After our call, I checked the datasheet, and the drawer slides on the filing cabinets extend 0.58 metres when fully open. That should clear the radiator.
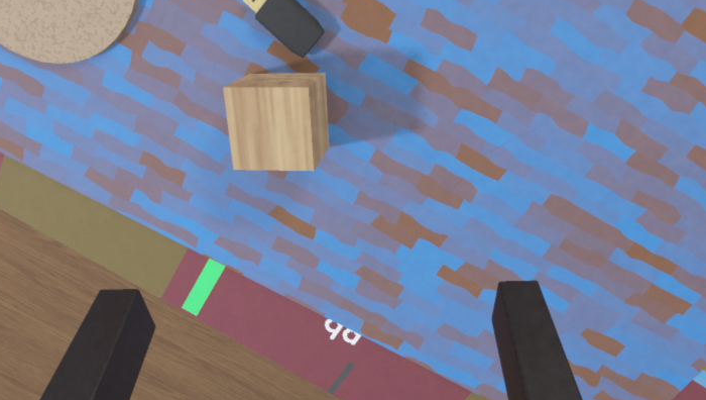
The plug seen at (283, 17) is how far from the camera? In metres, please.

~0.26 metres.

